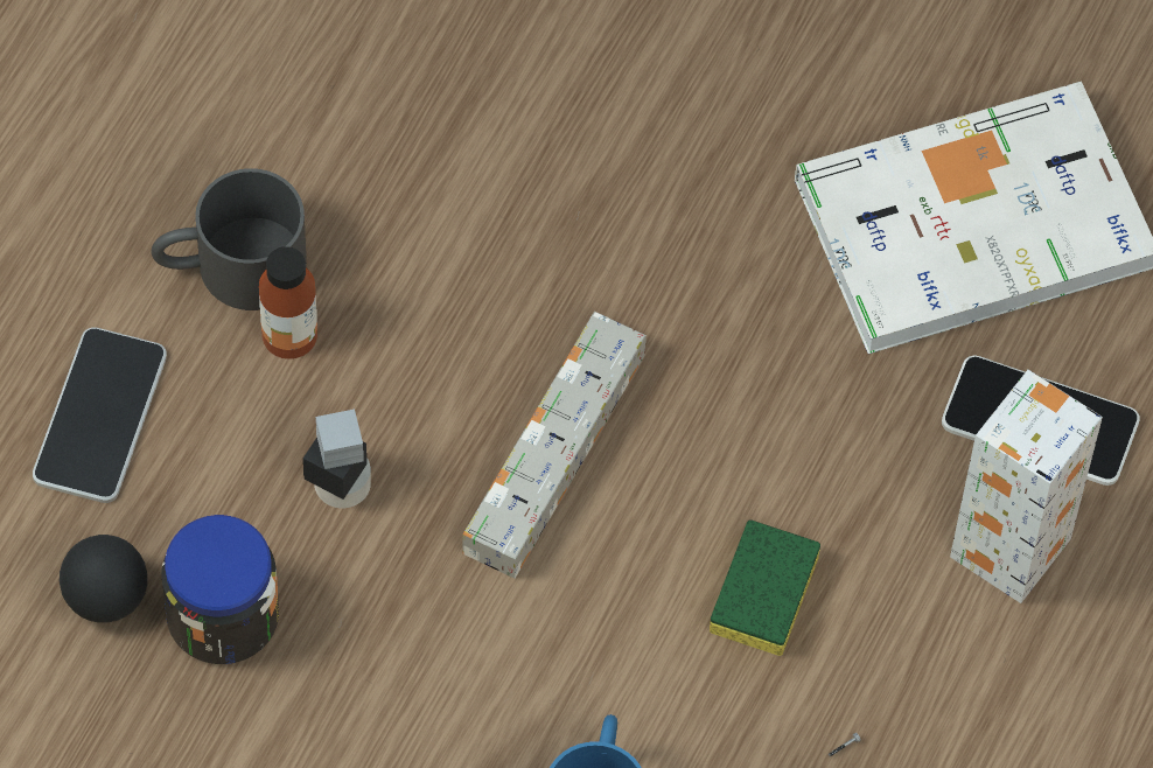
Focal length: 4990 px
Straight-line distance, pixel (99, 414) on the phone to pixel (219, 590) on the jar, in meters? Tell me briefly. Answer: I'd say 0.23 metres.
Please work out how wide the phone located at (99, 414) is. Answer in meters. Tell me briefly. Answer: Maybe 0.07 metres.
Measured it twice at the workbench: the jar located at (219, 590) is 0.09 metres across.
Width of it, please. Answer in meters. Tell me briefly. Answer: From what you told me, 0.09 metres.
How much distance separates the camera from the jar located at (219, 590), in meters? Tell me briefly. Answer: The depth is 3.91 metres.
